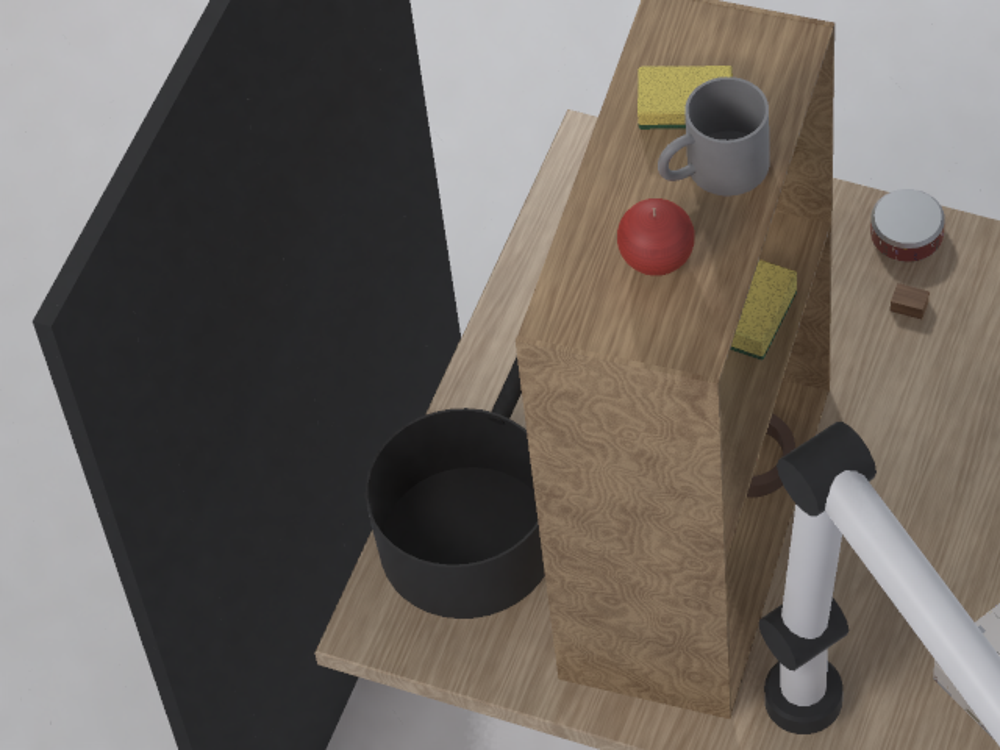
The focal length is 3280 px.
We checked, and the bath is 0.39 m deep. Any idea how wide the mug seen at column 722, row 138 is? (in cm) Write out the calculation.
Distance from the camera ≈ 300.1 cm
Endpoints: (686, 123), (768, 148)
Size in the image = √((768 - 686)² + (148 - 123)²) = 86 px
True size = distance from the camera × size in the image / focal length = 300.1 × 86 / 3280 = 7.9 cm
